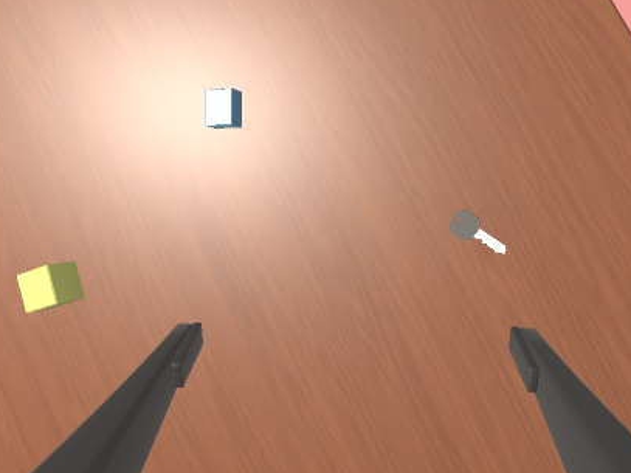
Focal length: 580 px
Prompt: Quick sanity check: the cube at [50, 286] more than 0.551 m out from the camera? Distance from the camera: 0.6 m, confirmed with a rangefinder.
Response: yep

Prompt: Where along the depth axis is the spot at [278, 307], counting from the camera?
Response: 0.563 m

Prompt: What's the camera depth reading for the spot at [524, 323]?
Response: 0.487 m

